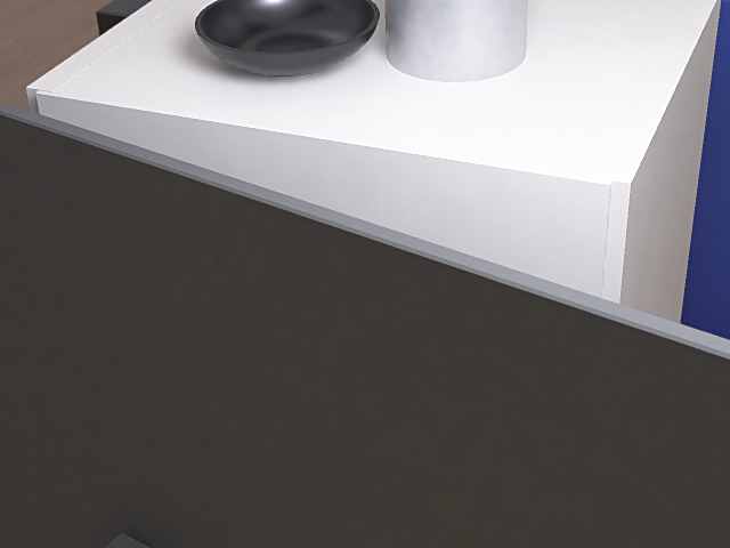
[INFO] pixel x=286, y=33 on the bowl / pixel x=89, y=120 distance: 12.8 centimetres
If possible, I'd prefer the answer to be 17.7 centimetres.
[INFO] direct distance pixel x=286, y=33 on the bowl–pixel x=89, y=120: 12.8 centimetres
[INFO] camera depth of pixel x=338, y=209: 63.6 centimetres
